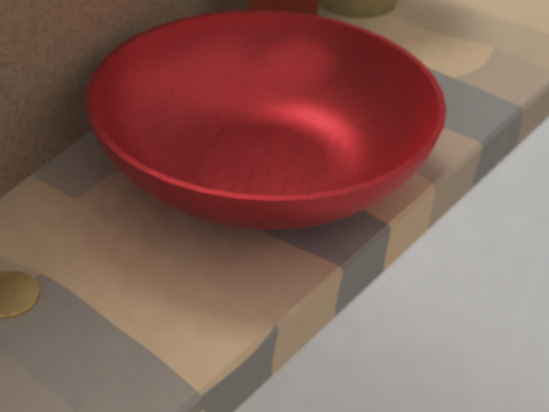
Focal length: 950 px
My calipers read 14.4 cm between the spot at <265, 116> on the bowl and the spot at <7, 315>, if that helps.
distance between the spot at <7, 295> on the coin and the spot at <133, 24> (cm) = 13.5
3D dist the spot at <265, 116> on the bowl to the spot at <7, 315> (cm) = 14.4
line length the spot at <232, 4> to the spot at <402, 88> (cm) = 12
